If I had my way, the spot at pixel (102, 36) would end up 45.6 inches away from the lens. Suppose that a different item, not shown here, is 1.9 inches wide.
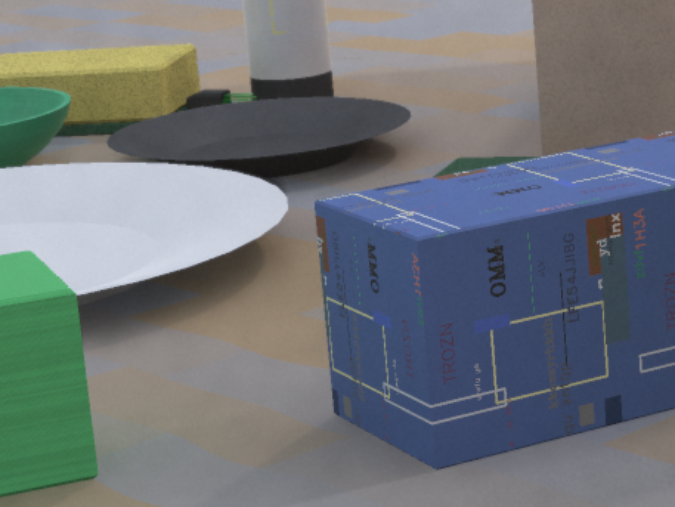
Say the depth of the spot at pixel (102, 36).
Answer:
approx. 60.4 inches
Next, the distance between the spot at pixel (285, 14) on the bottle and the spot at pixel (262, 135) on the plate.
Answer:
approx. 4.1 inches
